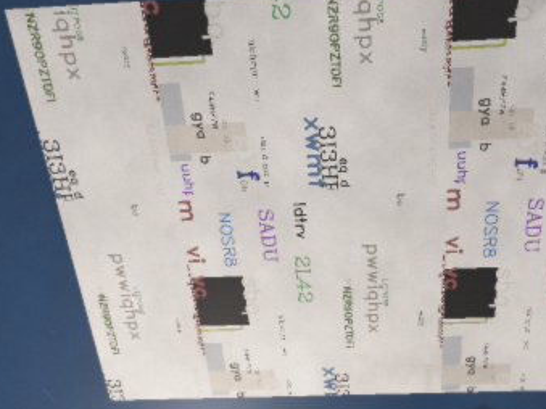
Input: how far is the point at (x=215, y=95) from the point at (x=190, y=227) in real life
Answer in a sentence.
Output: The distance is about 6.7 centimetres.
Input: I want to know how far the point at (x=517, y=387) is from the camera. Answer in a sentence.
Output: I'd estimate 19.7 centimetres.
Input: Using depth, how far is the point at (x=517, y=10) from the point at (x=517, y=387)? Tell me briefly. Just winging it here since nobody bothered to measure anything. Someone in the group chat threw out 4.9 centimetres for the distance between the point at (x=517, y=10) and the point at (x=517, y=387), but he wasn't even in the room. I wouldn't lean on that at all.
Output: Somewhere around 19.6 centimetres.
